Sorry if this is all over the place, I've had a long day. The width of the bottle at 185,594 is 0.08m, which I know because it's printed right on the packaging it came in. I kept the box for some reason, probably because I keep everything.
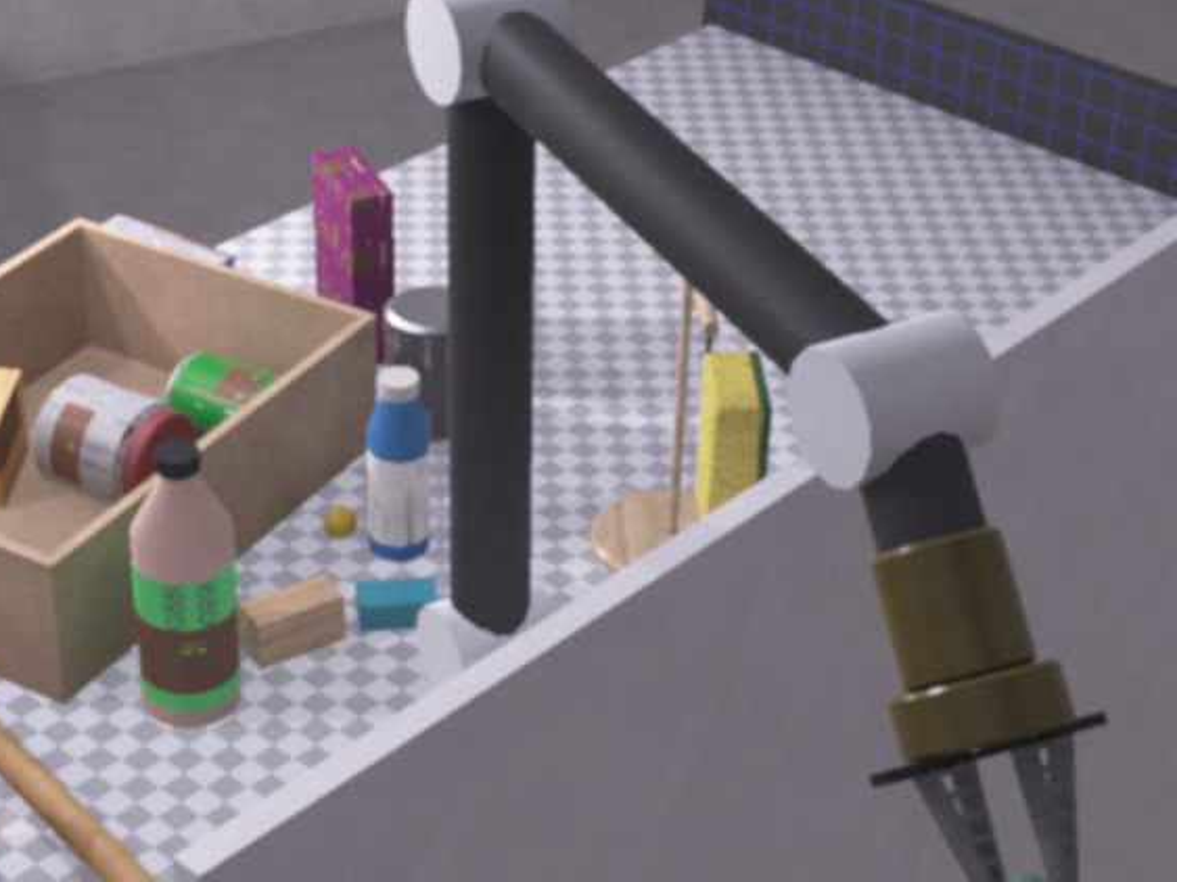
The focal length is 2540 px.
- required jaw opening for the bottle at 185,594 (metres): 0.08
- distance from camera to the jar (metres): 2.3
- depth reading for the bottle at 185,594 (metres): 2.02
